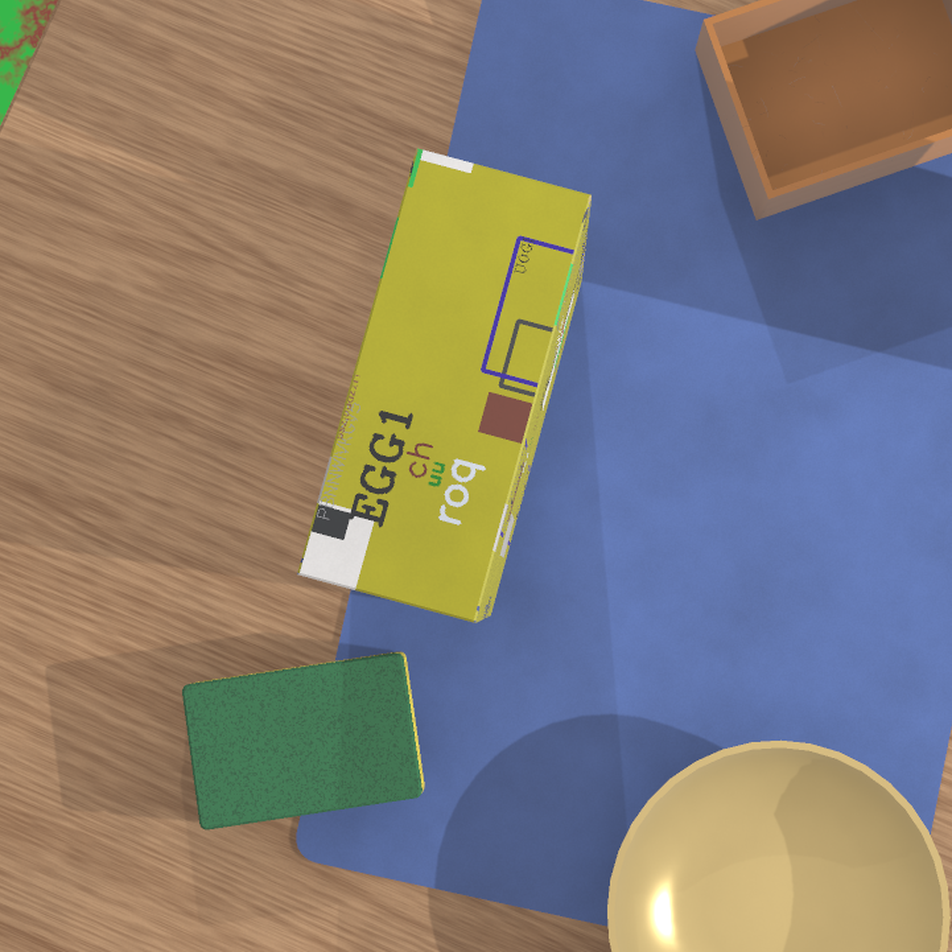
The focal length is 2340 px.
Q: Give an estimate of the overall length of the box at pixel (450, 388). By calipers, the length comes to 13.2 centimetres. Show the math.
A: Actual span ≈ 13.2 cm, as given
Answer: 13.2 cm
